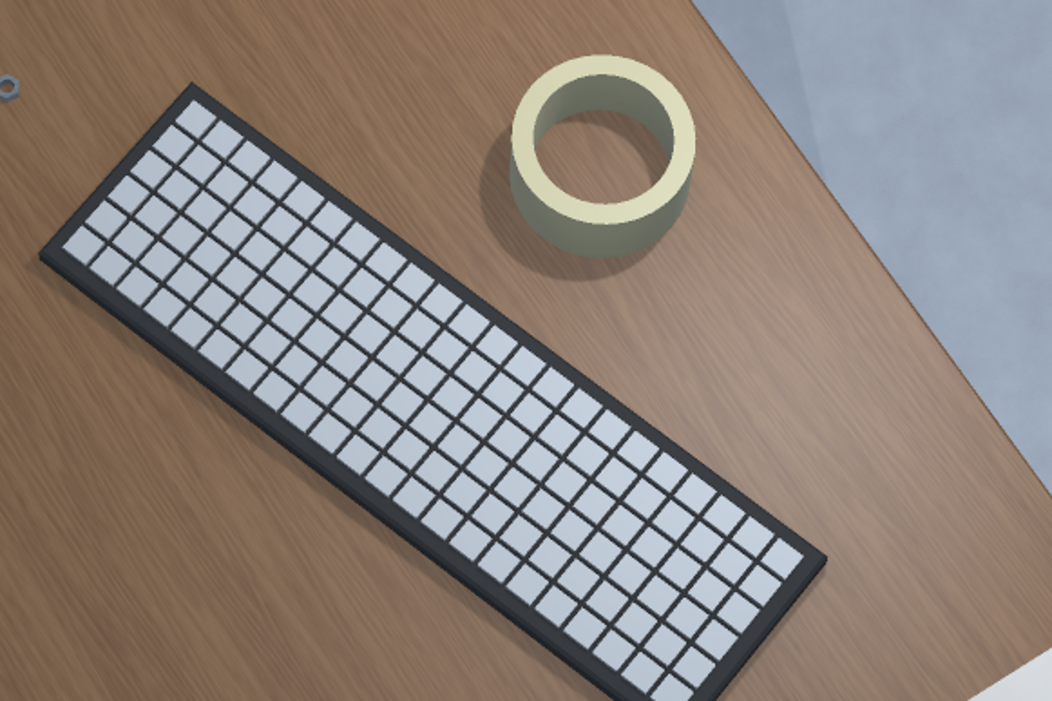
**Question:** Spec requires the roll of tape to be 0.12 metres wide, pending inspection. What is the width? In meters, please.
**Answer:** 0.1

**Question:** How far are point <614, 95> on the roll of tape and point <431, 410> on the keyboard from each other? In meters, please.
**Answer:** 0.21

